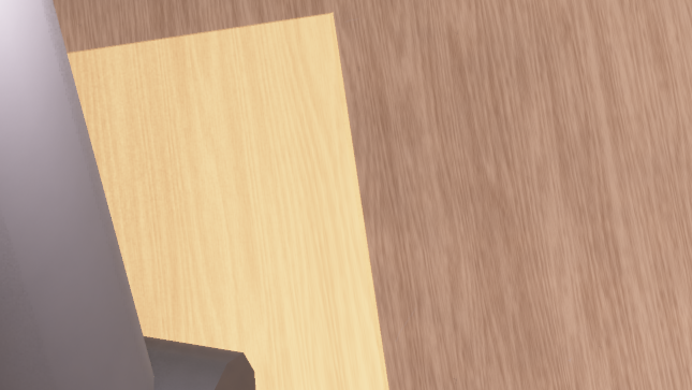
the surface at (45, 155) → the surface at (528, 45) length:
150.6 centimeters
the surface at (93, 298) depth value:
125 centimeters
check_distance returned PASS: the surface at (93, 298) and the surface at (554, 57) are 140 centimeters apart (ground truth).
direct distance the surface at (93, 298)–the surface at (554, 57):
140 centimeters
